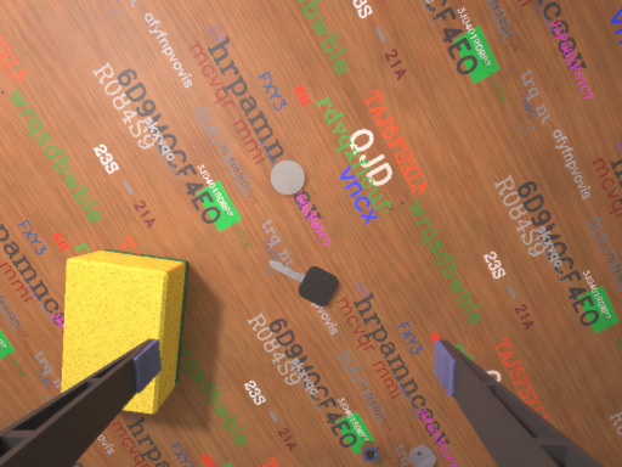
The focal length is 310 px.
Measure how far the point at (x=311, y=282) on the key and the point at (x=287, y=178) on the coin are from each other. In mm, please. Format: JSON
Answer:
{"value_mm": 80}
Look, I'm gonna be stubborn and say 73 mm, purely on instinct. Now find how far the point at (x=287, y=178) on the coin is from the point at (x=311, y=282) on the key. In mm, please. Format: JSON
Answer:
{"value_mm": 80}
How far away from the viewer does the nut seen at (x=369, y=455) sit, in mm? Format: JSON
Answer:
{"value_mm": 252}
